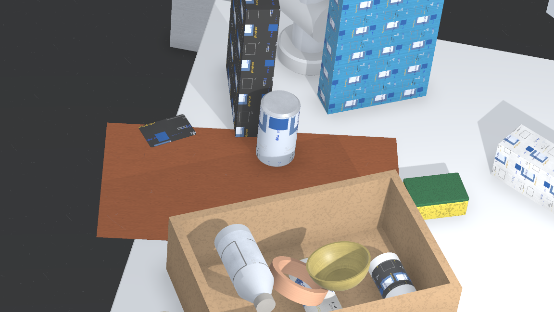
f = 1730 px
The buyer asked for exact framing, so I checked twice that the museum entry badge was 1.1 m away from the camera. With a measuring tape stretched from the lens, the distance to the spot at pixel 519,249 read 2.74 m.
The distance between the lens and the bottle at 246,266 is 2.48 m.
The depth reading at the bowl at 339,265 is 2.57 m.
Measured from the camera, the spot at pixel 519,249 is 2.74 m away.
